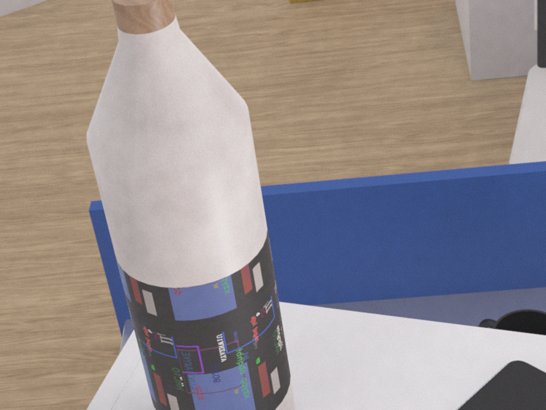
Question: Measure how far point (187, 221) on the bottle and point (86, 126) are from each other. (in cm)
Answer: 302.6 centimeters

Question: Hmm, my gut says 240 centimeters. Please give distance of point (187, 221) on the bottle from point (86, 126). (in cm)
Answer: 302.6 centimeters

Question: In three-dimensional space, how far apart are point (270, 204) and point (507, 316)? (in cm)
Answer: 31.7 centimeters

